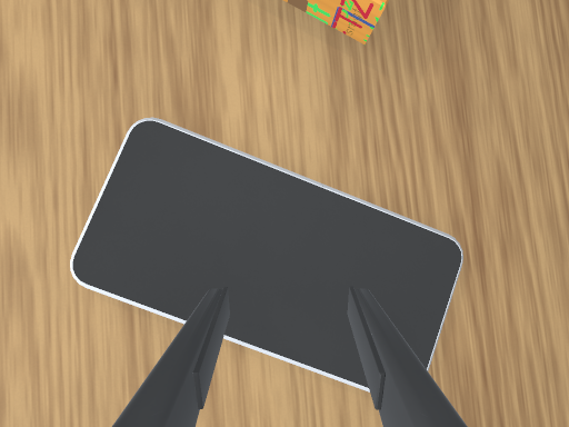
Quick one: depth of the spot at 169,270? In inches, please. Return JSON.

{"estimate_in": 5}

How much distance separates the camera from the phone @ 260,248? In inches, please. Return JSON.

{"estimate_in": 5}

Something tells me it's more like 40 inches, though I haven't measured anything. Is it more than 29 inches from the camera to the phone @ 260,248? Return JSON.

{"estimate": false}

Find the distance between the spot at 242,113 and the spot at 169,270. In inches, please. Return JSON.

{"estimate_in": 3}

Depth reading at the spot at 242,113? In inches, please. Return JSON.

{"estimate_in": 5}

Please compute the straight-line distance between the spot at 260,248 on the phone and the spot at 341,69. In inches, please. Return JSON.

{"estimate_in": 4}

